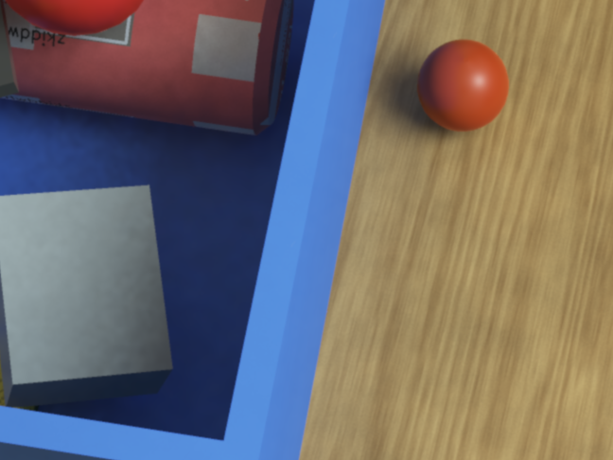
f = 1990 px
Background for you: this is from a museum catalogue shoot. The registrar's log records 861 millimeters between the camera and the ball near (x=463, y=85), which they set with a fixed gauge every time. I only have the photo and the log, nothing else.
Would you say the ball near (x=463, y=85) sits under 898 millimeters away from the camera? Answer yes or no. yes
